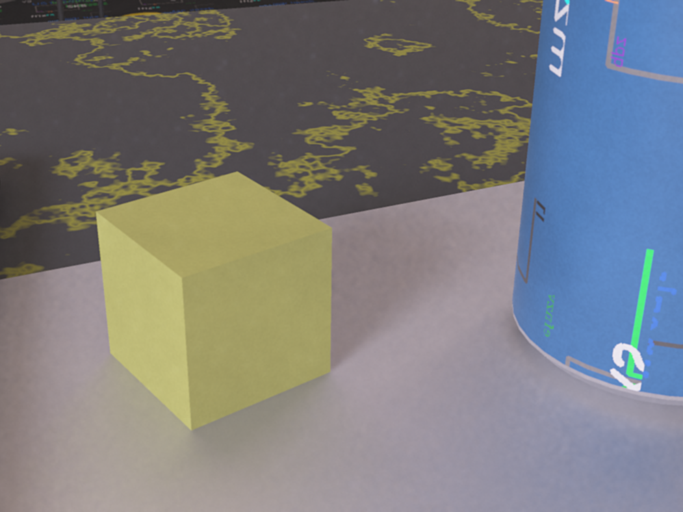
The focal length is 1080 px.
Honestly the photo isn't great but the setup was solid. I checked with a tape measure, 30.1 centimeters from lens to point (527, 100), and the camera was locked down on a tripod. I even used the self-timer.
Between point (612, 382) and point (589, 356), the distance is 0.5 centimeters.
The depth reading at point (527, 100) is 30.1 centimeters.
